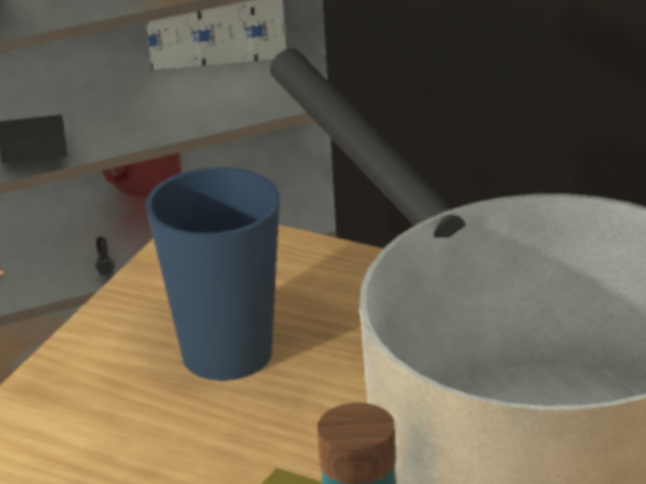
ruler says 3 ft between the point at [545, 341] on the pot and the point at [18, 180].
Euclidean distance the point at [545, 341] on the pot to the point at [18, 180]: 3 ft
